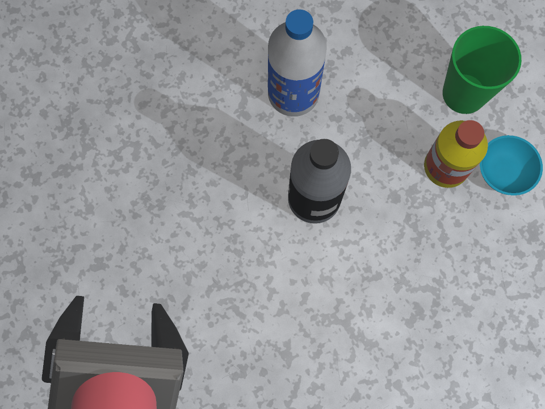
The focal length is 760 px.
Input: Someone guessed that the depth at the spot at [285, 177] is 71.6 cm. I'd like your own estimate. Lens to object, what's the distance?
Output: 97.3 cm.
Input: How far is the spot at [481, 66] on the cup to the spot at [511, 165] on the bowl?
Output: 13.3 cm.
